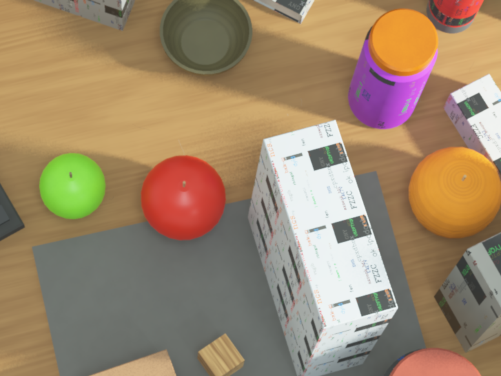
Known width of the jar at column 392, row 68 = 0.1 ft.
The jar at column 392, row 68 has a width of 0.1 ft.
